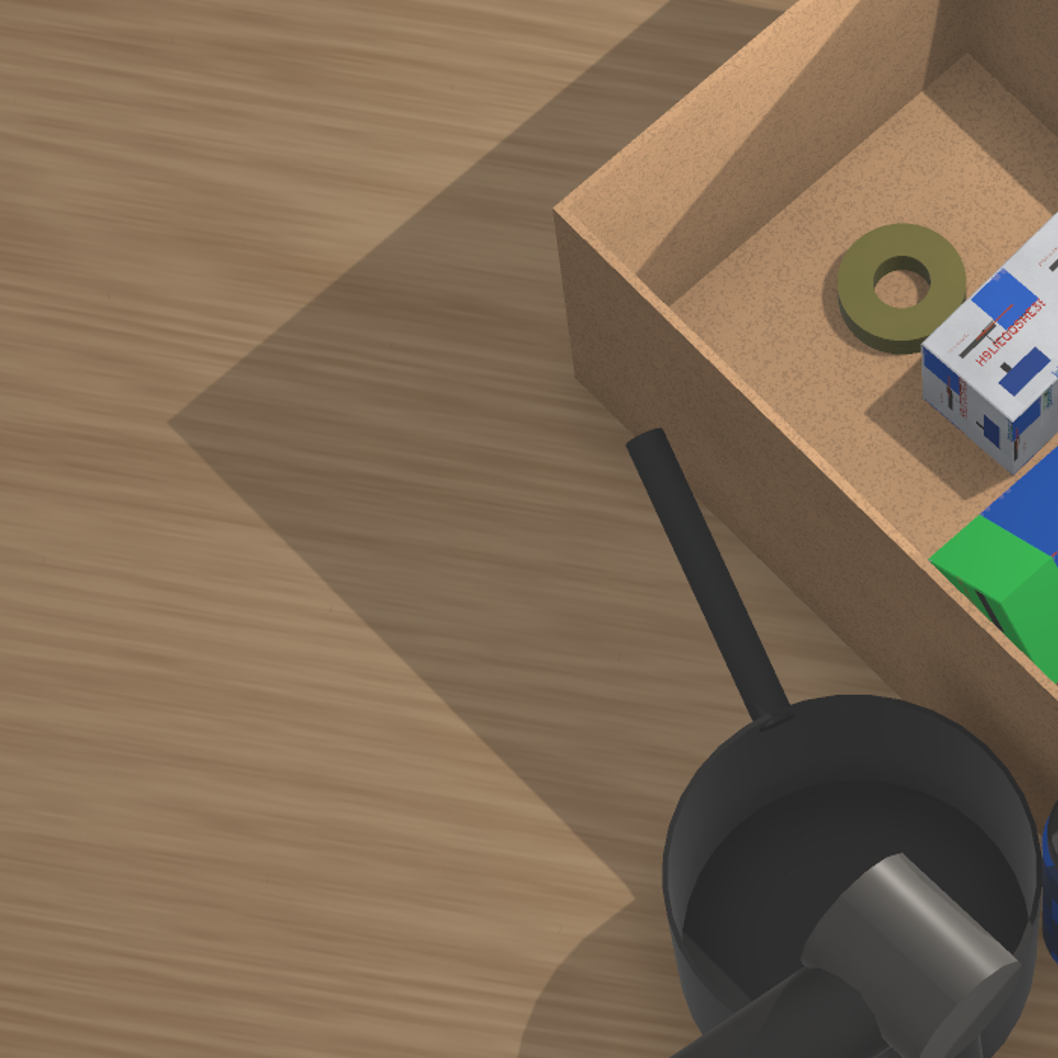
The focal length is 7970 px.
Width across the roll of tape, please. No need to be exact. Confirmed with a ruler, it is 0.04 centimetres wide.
It looks closer to 7 centimetres, so I'd double-check that 0.04 centimetres.
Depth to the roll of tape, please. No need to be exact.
443 centimetres
